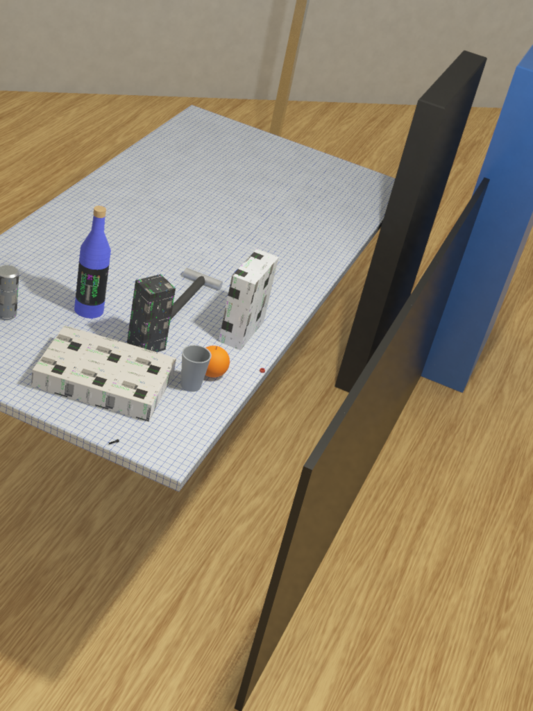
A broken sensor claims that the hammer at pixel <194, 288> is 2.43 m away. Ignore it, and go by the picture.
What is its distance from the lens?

2.84 m

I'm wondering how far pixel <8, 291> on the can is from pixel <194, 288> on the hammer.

0.52 m

